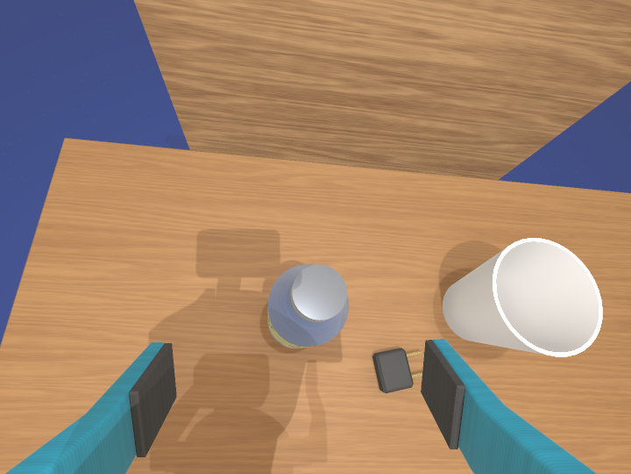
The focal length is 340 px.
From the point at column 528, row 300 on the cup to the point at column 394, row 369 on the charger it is 5.7 in.
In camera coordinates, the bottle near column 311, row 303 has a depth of 7.2 in.
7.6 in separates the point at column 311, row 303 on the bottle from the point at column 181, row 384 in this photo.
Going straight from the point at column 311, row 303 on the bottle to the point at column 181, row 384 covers 7.6 in.
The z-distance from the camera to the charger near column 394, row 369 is 12.5 in.
